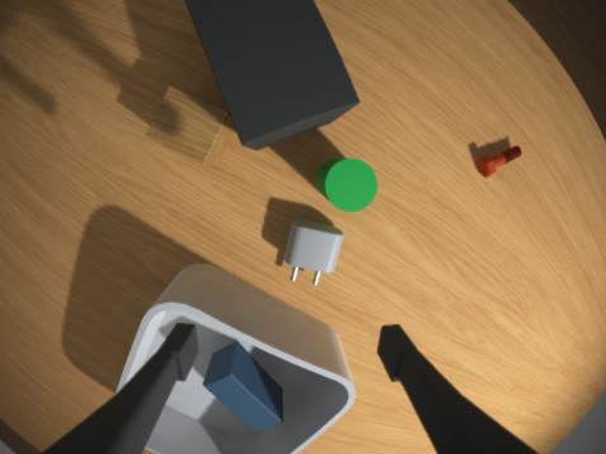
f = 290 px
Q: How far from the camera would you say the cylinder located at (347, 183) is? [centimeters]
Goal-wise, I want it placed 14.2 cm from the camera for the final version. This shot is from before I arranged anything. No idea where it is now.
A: 18.5 cm
